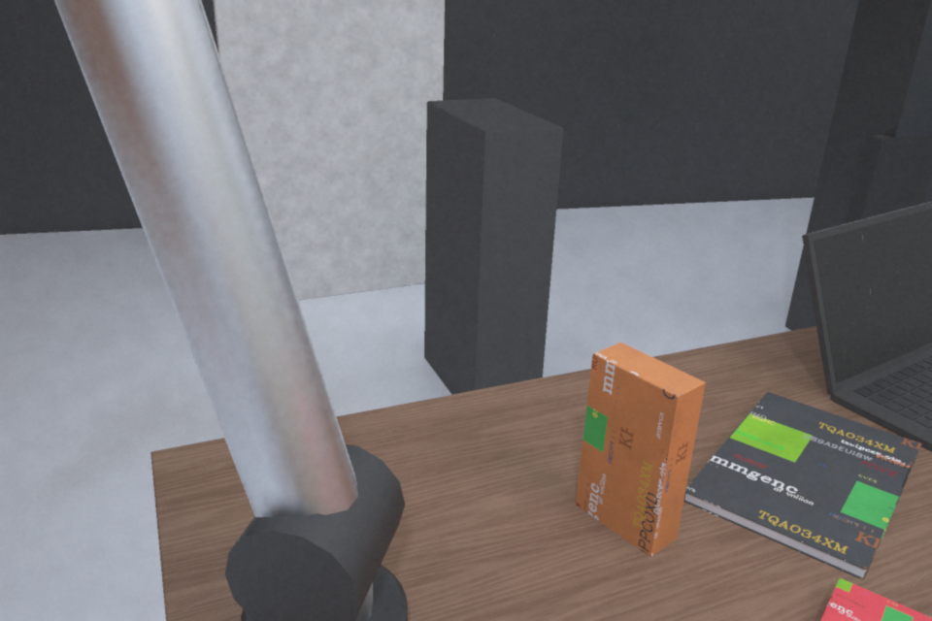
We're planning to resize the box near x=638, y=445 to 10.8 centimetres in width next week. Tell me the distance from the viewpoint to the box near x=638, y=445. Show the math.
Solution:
Real size ≈ 9.7 cm
Edge pixels: (582, 439), (690, 459)
Size in pixels = √((690 − 582)² + (459 − 439)²) = 110 px
Focal length ≈ 790 px
Depth = focal length × real size ÷ size in pixels = 790 × 9.7 ÷ 110 = 69.7 cm
